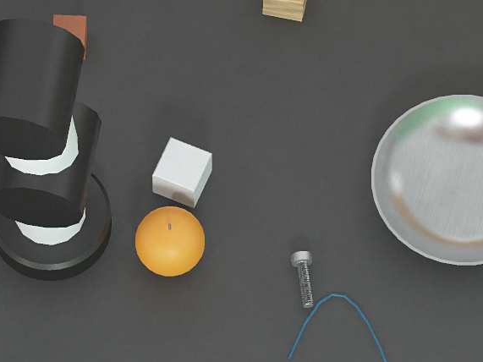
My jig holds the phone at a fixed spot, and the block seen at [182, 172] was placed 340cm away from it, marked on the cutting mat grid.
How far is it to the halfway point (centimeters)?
170cm
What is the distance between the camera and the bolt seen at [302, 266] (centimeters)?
340cm
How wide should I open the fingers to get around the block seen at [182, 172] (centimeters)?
5cm
